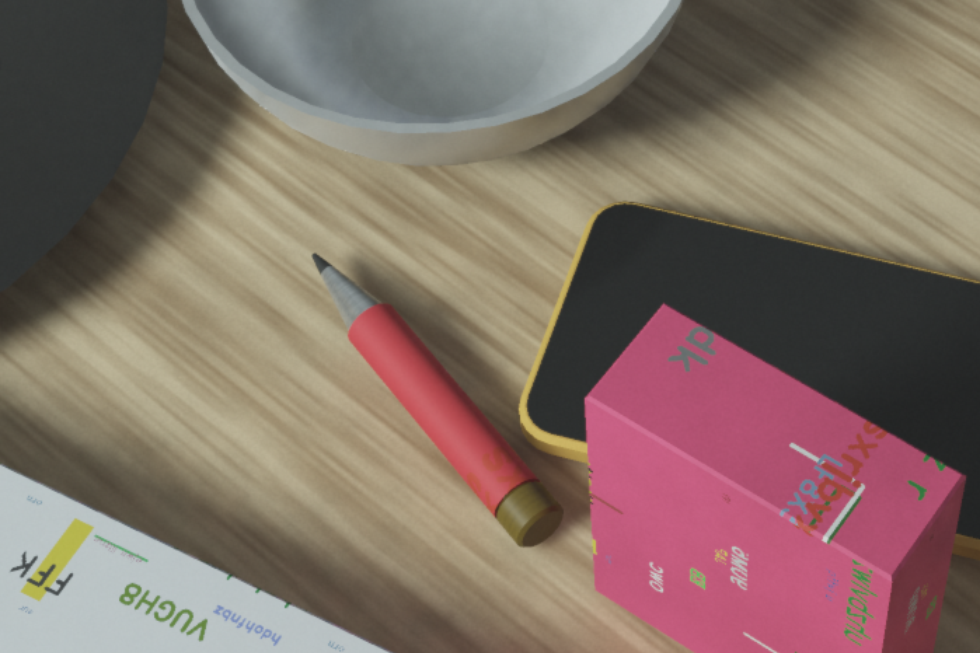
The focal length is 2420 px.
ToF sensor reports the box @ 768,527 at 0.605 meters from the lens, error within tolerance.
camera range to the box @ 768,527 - 0.605 meters
